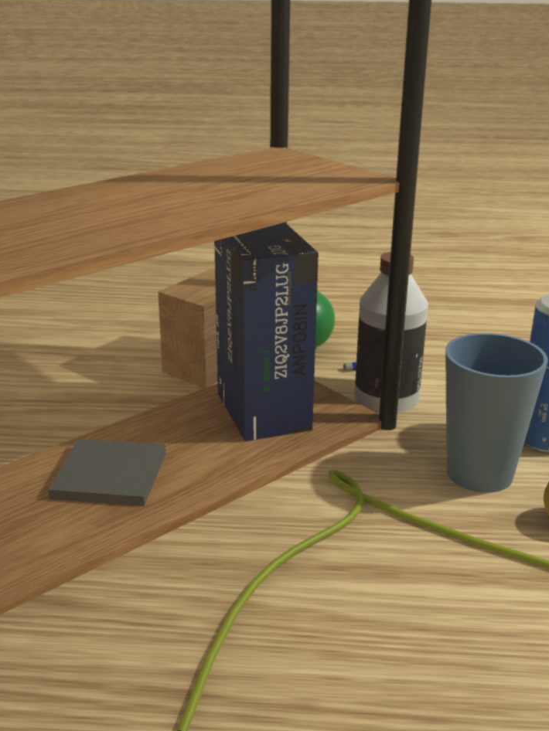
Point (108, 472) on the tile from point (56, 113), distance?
1563 mm
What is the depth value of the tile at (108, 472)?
718 mm
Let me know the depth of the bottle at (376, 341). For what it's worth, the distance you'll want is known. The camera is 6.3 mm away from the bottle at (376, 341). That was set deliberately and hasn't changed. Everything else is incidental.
6.3 mm can't be right. It looks like about 814 mm.
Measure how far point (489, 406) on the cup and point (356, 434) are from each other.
147 mm
